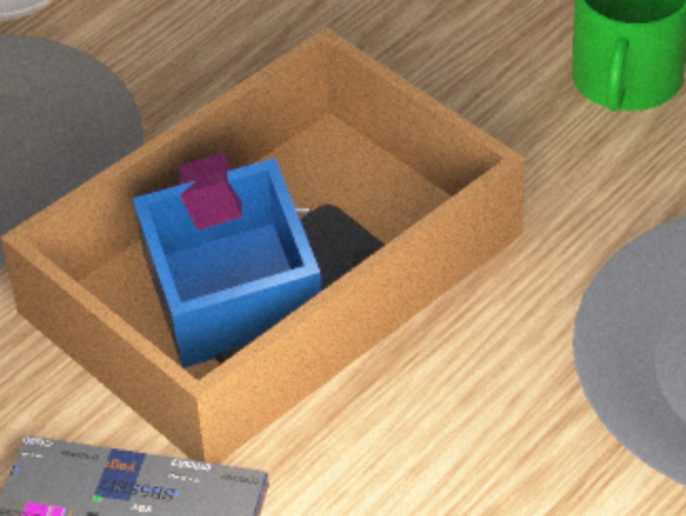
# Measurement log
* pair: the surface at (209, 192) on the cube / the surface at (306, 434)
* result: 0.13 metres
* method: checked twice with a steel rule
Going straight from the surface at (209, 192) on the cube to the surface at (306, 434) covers 0.13 metres.
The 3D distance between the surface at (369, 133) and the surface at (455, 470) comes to 0.23 metres.
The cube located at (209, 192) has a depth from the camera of 1.05 metres.
